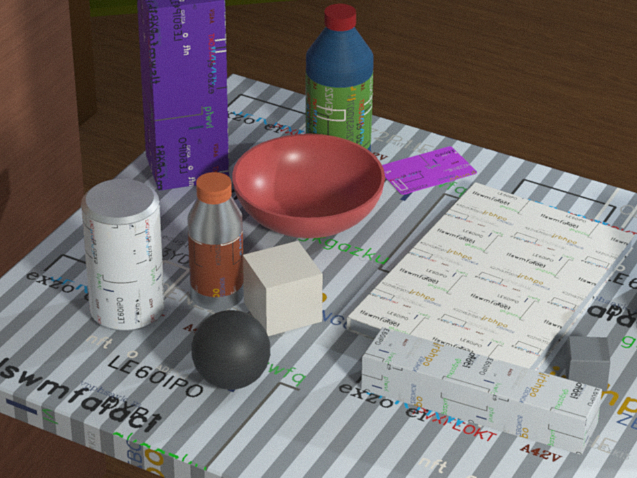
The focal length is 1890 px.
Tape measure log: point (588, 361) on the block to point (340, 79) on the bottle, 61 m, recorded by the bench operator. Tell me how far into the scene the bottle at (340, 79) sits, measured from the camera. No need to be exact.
approx. 1.8 m
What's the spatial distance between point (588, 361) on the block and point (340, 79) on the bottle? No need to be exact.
Roughly 0.4 m. The 61 m figure must have the wrong number or unit.
